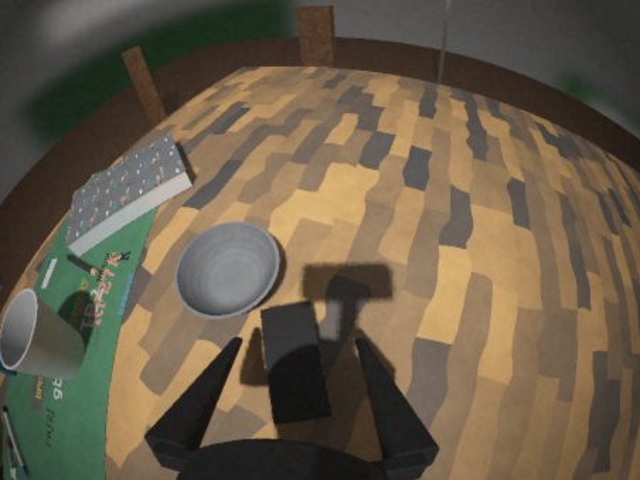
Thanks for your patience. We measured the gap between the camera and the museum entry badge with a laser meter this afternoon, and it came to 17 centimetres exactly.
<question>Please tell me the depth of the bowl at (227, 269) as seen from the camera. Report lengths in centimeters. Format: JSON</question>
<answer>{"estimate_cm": 23.4}</answer>
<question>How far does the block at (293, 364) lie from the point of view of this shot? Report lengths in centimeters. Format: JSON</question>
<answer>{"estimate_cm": 16.5}</answer>
